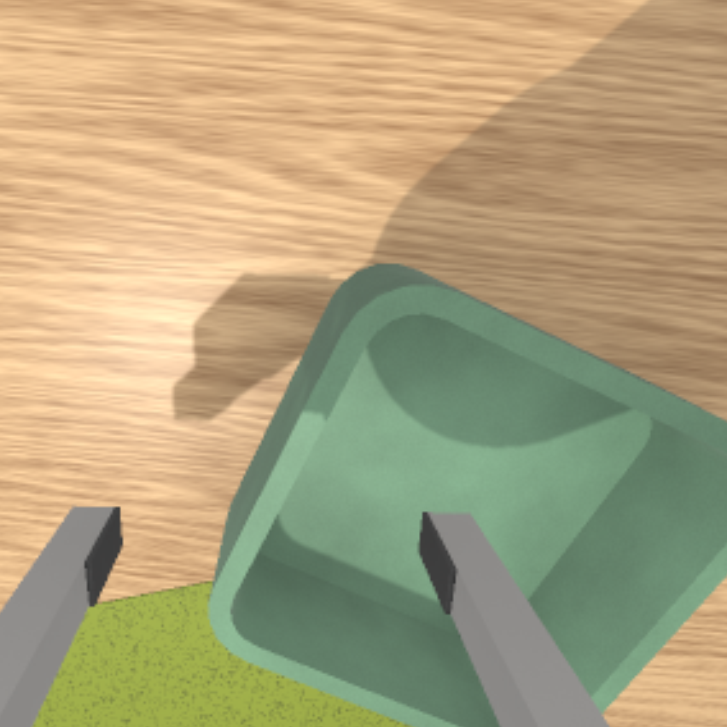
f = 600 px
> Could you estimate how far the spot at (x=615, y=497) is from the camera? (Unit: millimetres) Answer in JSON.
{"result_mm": 213}
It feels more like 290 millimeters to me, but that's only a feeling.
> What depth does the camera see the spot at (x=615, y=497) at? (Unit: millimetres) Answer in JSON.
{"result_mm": 213}
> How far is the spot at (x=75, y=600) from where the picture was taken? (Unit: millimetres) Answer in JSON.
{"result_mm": 105}
